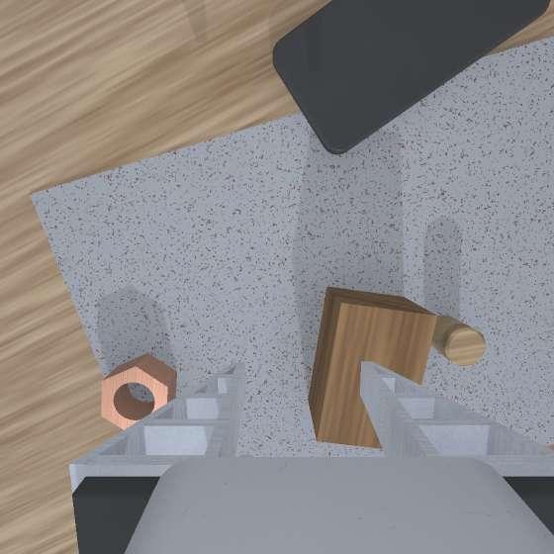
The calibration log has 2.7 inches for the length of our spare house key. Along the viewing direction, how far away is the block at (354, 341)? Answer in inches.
6.8
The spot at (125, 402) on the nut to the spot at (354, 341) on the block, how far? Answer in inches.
5.8
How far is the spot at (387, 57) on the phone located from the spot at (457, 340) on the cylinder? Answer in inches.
6.3
